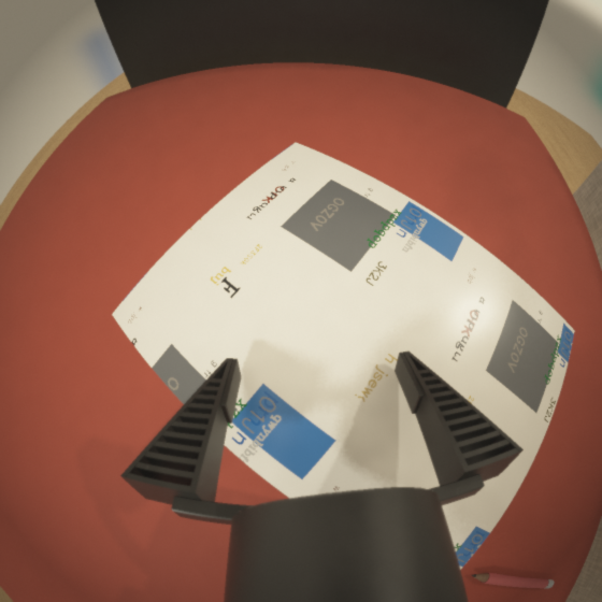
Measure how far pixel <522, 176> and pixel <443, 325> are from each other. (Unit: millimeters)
226 millimetres

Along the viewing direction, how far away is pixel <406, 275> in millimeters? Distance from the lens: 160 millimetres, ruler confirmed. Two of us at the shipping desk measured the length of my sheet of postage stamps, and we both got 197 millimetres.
160 millimetres

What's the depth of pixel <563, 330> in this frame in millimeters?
138 millimetres

